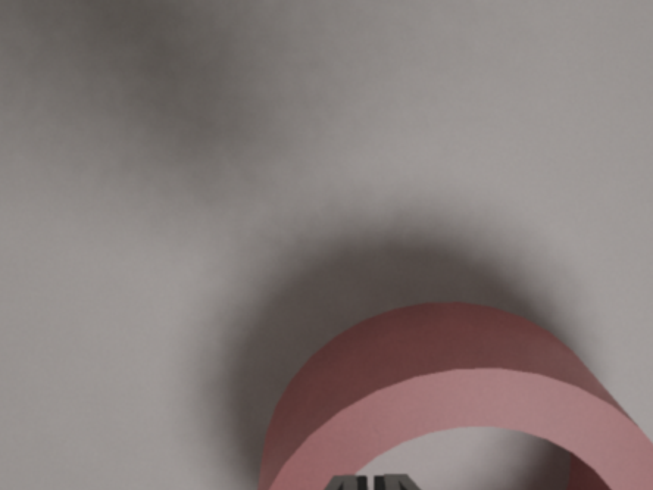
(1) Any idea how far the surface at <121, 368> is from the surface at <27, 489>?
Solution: Roughly 0.047 meters
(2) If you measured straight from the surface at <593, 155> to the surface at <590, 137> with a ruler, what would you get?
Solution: Roughly 0.005 meters
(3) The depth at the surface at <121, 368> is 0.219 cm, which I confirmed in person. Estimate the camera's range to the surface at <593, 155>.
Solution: Roughly 0.207 meters
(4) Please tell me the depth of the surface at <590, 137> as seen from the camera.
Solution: Roughly 0.206 meters
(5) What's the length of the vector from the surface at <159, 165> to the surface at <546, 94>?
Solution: Roughly 0.101 meters
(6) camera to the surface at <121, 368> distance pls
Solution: 0.219 cm can't be right. It looks like about 0.219 meters.
